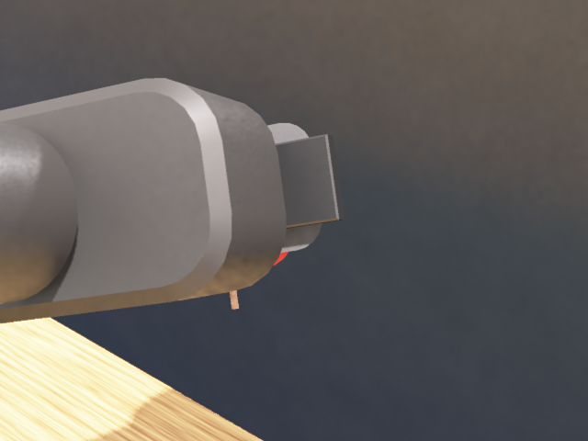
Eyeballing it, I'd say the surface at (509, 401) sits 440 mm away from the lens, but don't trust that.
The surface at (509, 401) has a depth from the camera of 663 mm.
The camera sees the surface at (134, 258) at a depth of 203 mm.
